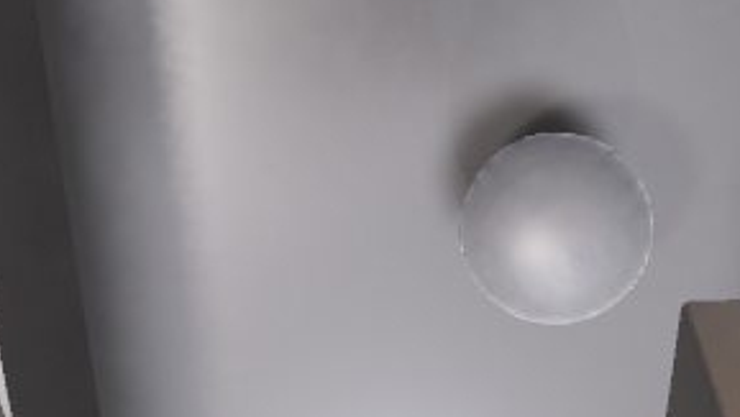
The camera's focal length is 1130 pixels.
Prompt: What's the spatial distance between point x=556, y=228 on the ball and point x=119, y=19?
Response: Approximately 0.1 m

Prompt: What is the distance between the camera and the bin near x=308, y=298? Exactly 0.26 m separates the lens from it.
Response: 0.26 m

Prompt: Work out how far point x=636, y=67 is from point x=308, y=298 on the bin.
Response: Approximately 0.09 m

